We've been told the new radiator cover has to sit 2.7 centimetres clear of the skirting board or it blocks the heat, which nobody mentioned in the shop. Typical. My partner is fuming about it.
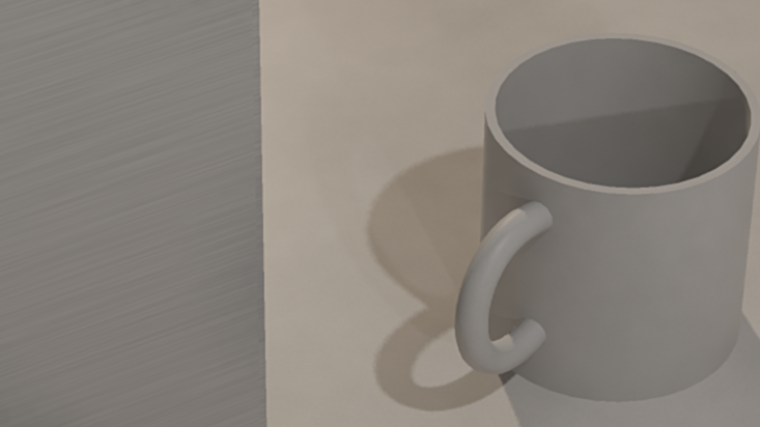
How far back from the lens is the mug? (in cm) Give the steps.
Physical size ≈ 11.5 cm
Edge pixels: (586, 398), (638, 35)
Apparent size = sqrt((638 - 586)^2 + (398 - 35)^2) = 367 px
Focal length ≈ 3170 px
Distance from the camera = focal length * physical size / apparent size = 3170 * 11.5 / 367 = 99.3 cm
